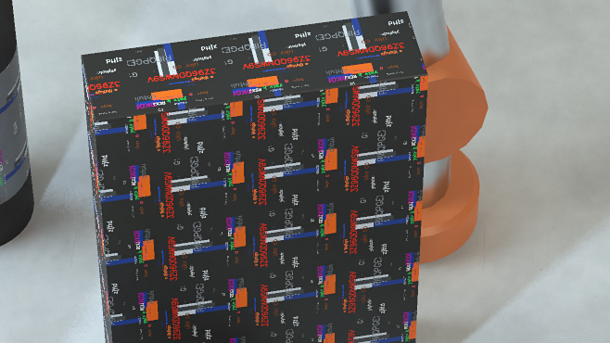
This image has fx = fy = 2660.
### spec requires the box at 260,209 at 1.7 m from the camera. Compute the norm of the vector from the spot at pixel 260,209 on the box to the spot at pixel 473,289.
0.26 m

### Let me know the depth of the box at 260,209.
1.6 m

